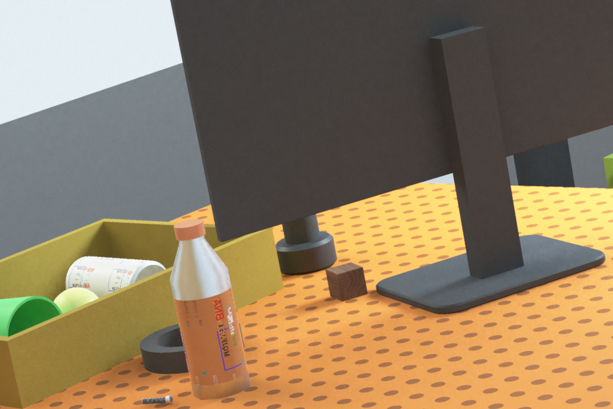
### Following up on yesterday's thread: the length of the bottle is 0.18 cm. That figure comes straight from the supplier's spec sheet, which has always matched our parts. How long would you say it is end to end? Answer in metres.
That 0.18 cm doesn't fit this picture. I'd estimate 0.18 meters.

